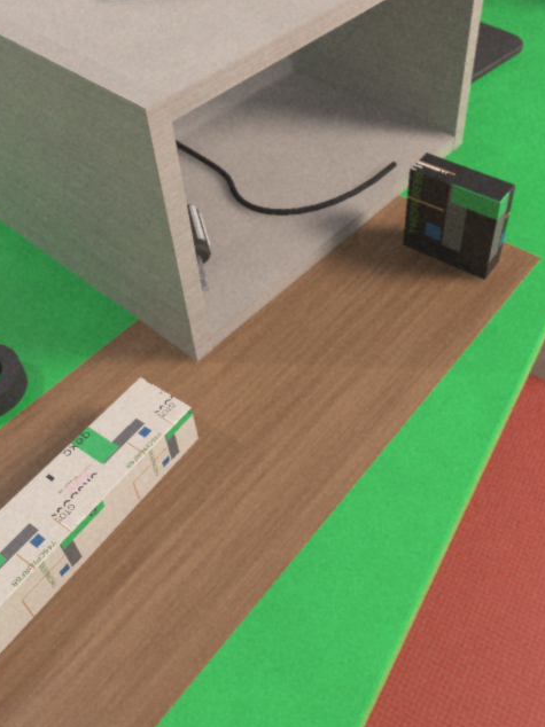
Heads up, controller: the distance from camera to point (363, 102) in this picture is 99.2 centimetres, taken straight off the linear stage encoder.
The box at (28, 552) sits 57.1 centimetres from the camera.
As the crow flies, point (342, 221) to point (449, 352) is 20.8 centimetres.
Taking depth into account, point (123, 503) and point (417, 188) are 42.9 centimetres apart.
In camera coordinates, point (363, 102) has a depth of 99.2 centimetres.
